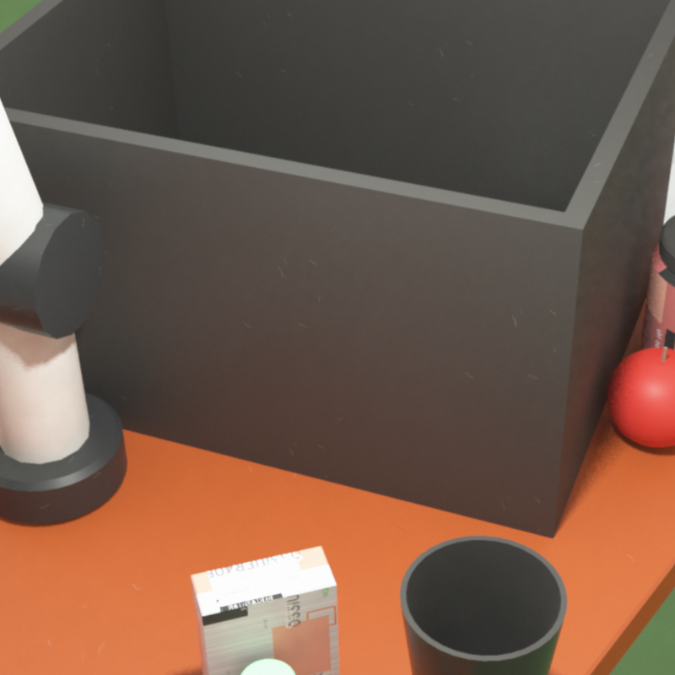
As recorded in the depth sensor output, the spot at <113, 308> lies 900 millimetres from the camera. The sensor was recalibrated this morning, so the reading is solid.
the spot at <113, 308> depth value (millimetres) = 900
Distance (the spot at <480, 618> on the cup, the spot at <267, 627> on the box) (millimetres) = 111
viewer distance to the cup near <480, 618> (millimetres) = 754
